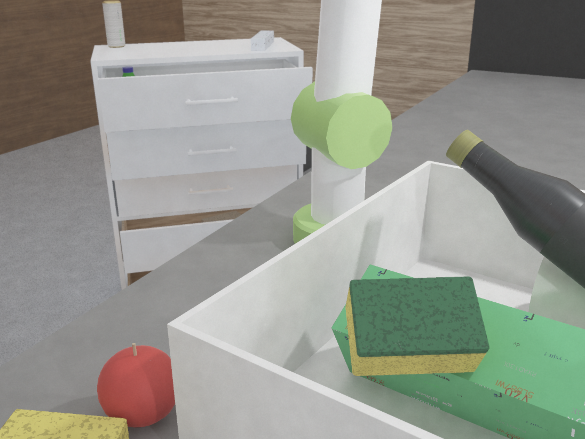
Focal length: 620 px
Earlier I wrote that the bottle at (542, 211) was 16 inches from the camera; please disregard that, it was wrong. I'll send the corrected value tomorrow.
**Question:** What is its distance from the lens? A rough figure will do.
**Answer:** 20 inches

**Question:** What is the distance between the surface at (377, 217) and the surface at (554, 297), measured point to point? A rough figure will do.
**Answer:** 7 inches

